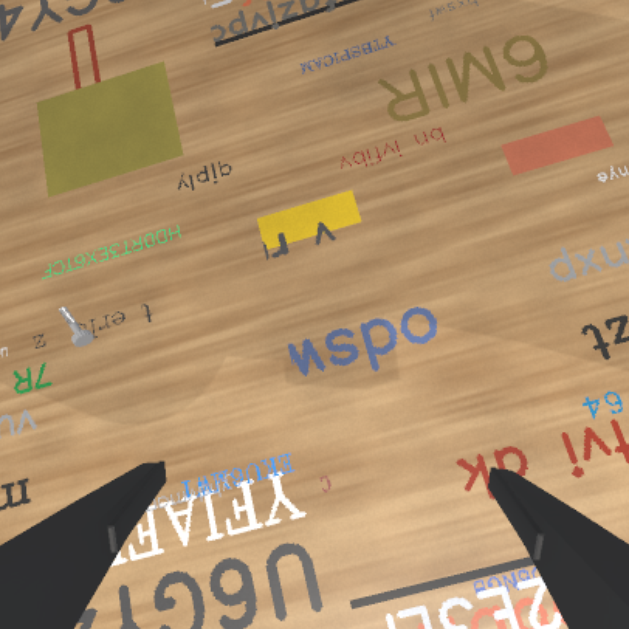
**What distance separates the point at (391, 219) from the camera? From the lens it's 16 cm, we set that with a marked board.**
16 cm.

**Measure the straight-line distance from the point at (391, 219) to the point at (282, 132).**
5.9 cm.

